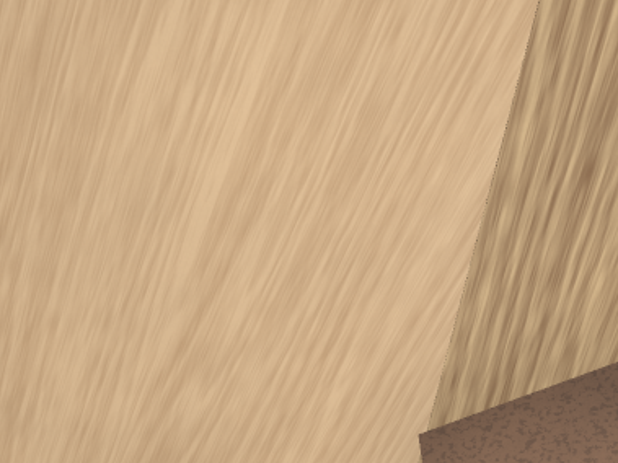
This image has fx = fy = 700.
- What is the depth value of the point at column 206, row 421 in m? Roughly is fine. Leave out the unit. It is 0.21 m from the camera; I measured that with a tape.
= 0.21
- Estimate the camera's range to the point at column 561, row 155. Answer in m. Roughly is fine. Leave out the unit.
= 0.17
